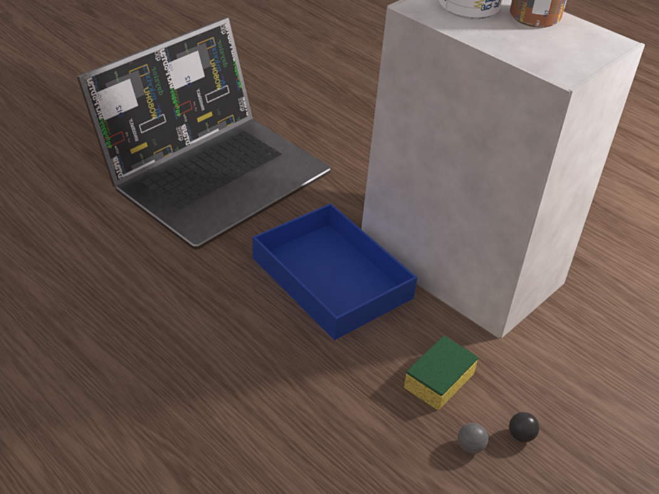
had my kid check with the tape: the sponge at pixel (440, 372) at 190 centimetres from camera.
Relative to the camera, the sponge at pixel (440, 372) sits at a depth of 190 centimetres.
